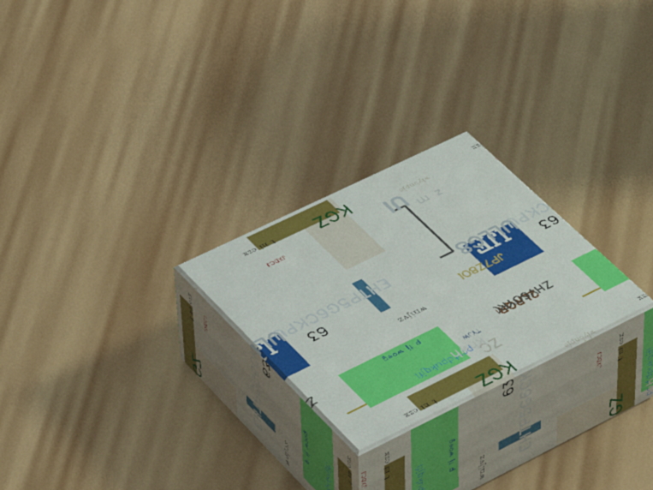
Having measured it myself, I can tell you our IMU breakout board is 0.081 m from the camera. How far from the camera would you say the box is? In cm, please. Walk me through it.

True span ≈ 9.0 cm
Opposite edges: (240, 421), (587, 241)
Span in the image = √((587 - 240)² + (421 - 241)²) = 391 px
Focal length ≈ 3670 px
Distance from the camera = focal length · true span / span in the image = 3670 · 9.0 / 391 = 84.5 cm
